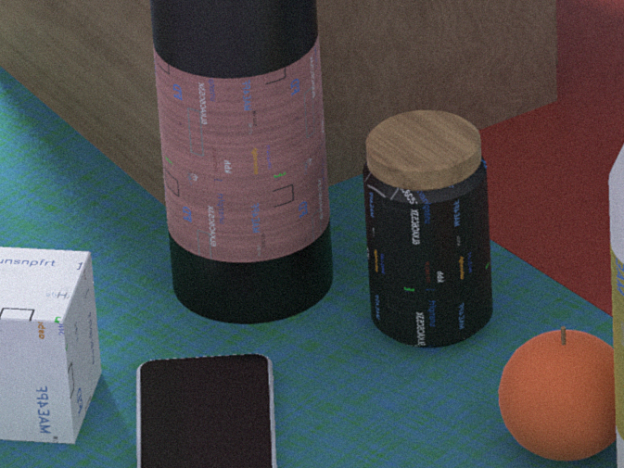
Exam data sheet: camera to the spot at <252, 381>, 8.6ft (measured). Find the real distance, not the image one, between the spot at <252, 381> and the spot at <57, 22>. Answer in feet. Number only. 0.9
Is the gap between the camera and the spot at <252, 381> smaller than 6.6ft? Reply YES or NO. NO
